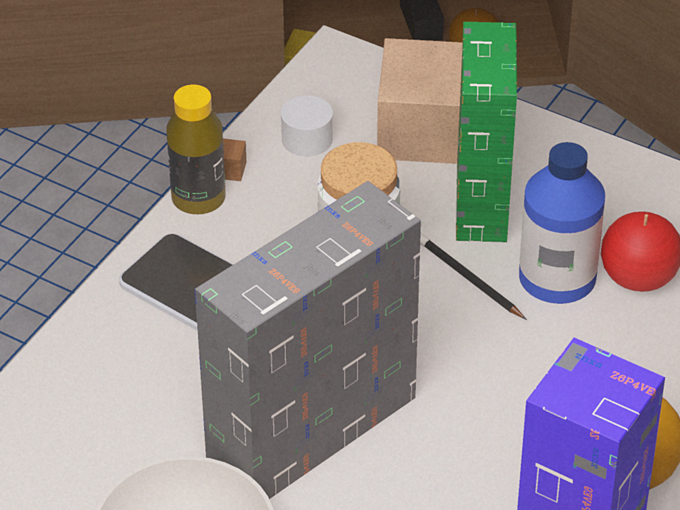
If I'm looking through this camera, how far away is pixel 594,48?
3.41 m

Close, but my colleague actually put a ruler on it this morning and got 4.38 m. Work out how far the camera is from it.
4.38 m

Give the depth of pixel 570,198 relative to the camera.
2.35 m

